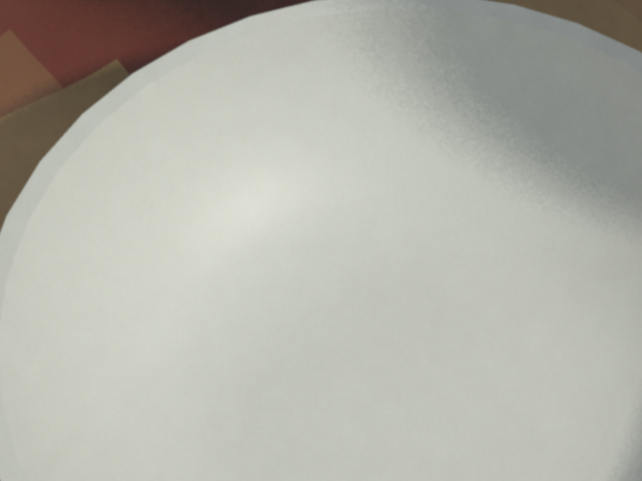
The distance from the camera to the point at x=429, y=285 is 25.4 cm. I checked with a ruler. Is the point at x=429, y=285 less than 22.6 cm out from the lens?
No.

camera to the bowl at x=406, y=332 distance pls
The depth is 25 cm.

